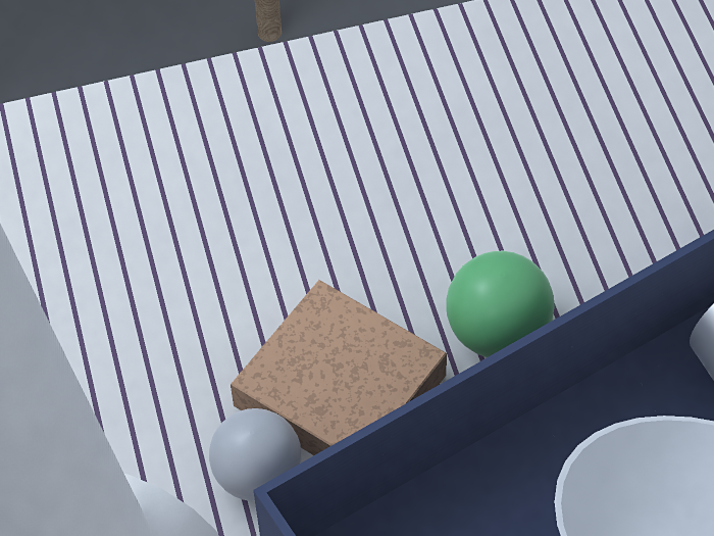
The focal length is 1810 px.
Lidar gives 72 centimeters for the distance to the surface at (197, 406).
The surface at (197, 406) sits 72 centimeters from the camera.
